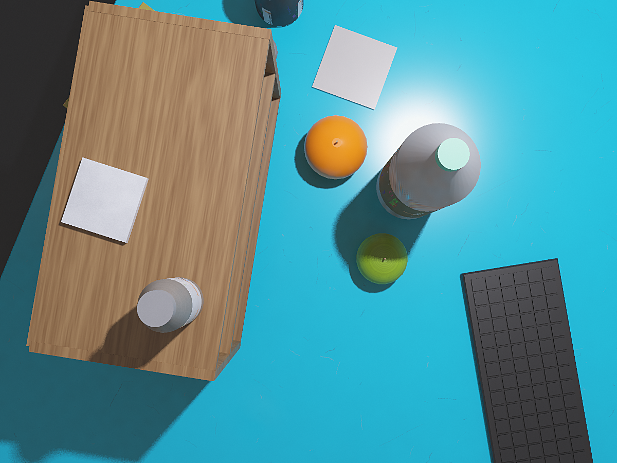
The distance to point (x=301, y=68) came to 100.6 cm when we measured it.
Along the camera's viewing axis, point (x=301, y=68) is 100.6 cm out.
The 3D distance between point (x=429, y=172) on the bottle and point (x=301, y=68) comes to 35.1 cm.
